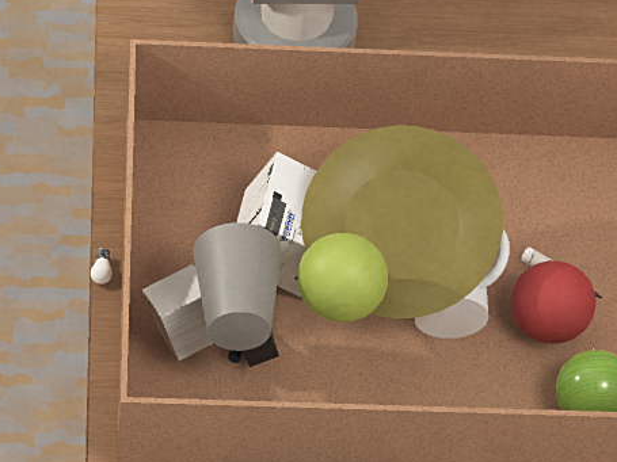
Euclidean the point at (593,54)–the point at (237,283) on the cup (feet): 1.8
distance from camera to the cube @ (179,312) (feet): 7.8
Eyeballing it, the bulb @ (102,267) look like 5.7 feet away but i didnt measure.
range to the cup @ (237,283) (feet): 7.6
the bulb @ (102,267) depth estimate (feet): 8
